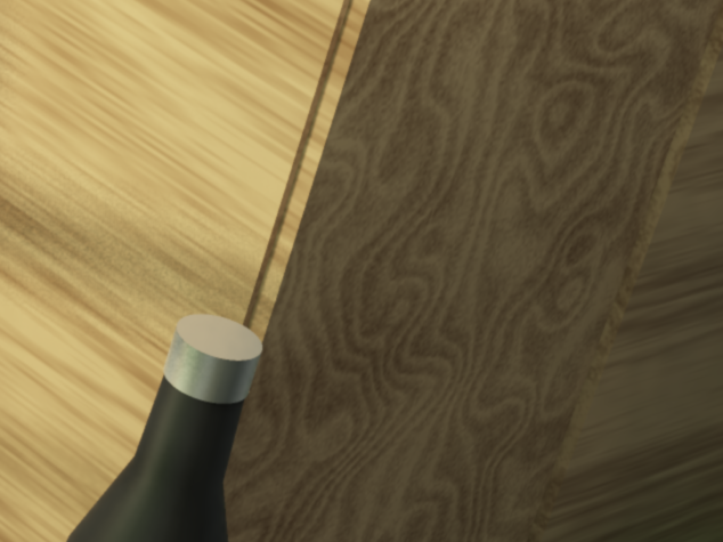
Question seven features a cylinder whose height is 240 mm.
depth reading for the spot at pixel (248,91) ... 1150 mm
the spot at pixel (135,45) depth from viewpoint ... 1181 mm
